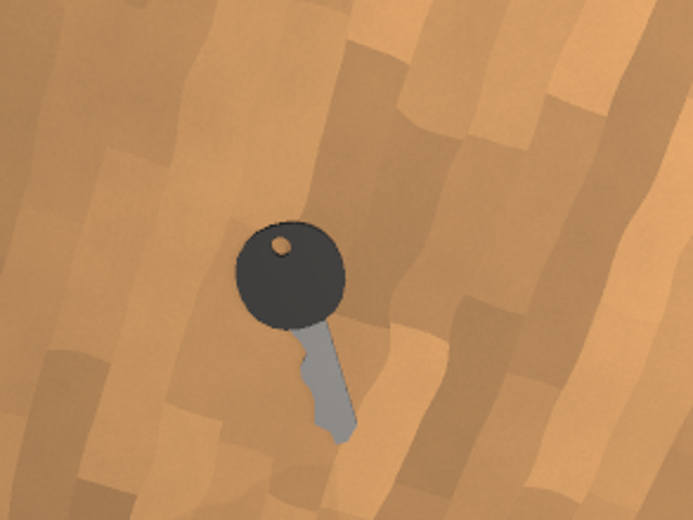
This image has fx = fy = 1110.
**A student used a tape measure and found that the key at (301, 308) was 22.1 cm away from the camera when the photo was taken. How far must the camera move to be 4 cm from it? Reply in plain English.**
It works out to 18.1 cm.

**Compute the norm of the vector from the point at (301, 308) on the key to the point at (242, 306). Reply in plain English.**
It comes to 1.2 cm.

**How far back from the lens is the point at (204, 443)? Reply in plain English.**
23.2 cm from the camera.

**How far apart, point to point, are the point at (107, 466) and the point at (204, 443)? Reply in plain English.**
2.2 cm

